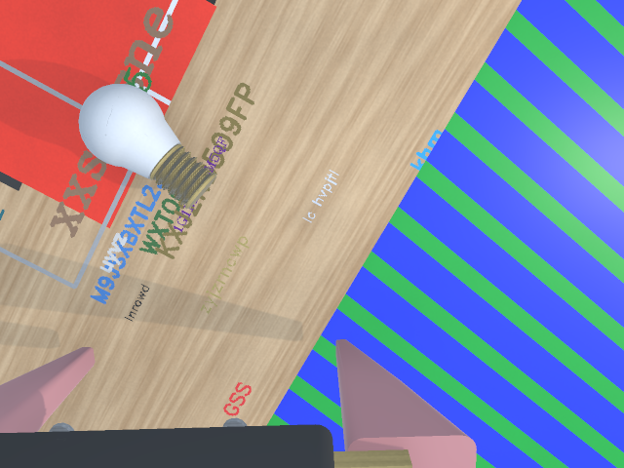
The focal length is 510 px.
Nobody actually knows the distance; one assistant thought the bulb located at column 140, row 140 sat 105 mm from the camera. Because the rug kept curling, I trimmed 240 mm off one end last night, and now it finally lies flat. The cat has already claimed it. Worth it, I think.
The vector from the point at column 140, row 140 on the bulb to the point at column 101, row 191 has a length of 33 mm.
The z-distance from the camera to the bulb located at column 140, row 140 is 137 mm.
